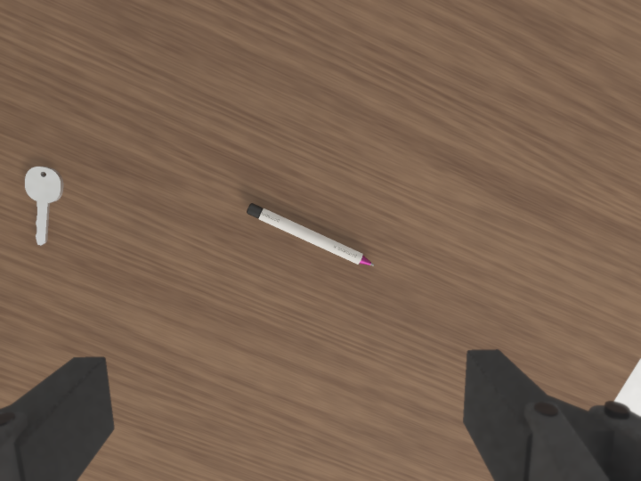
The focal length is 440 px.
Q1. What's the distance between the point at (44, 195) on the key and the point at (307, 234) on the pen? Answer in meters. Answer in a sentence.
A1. The straight-line distance between the point at (44, 195) on the key and the point at (307, 234) on the pen is 0.194 meters.

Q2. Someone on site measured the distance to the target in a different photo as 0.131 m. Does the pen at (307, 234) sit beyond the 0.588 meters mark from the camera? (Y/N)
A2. N

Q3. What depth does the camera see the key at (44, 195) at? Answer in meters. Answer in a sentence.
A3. Seen from the camera, the key at (44, 195) lies at a depth of 0.324 meters.

